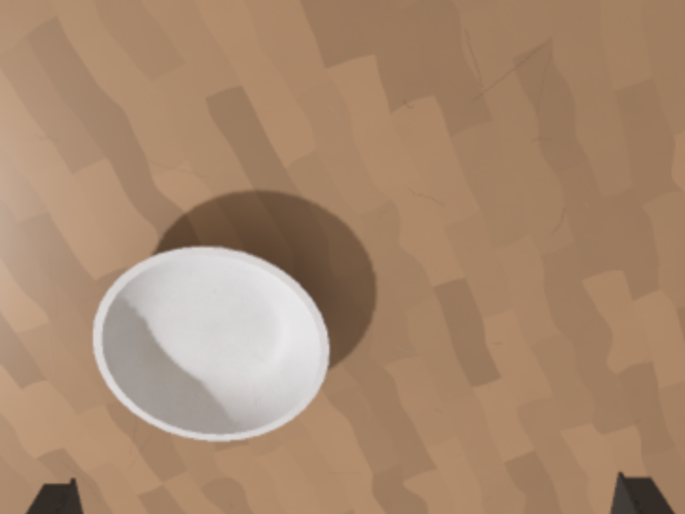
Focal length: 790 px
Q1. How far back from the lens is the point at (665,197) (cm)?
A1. About 27.4 centimeters.

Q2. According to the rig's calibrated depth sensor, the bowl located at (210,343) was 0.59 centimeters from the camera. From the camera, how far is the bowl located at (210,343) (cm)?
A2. That 0.59 centimeters doesn't fit this picture. I'd estimate 29.5 centimeters.

